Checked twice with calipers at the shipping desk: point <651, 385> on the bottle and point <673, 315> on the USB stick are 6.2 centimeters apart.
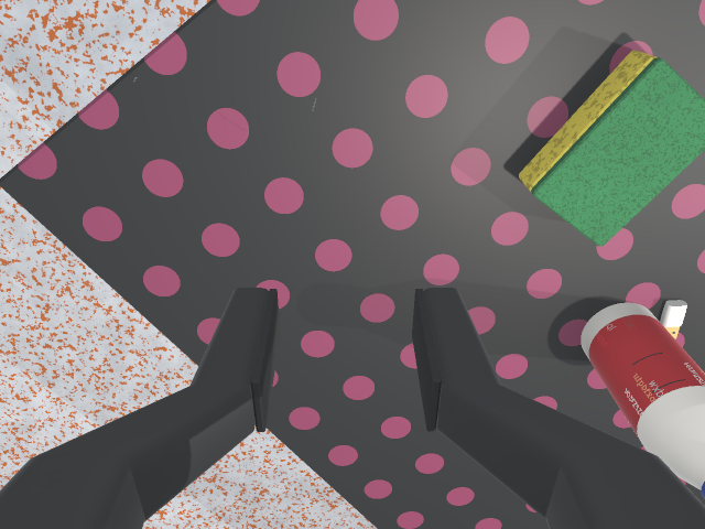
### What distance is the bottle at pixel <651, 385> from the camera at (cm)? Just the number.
24.4

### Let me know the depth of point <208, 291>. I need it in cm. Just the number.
27.8

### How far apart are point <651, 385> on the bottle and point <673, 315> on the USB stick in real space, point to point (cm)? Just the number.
6.2

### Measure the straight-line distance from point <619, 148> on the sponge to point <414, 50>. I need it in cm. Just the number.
9.1

